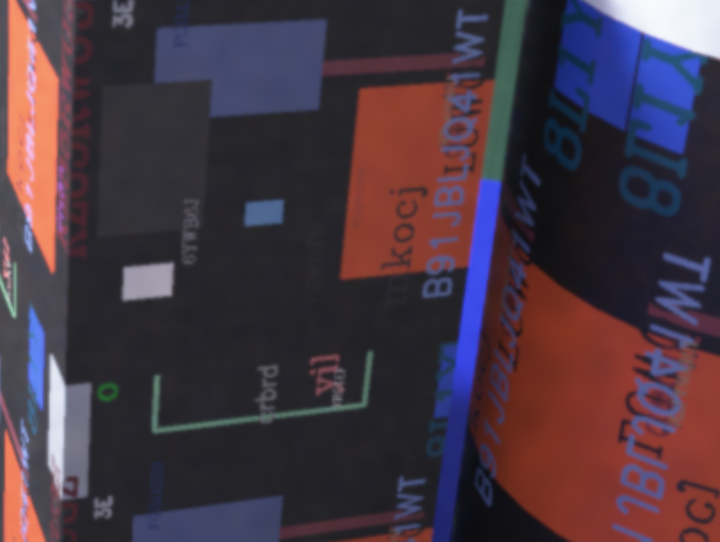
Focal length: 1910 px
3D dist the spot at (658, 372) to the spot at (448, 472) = 0.163 meters
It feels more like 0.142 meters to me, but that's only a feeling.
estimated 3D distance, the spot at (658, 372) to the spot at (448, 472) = 0.163 meters
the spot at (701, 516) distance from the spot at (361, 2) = 0.092 meters
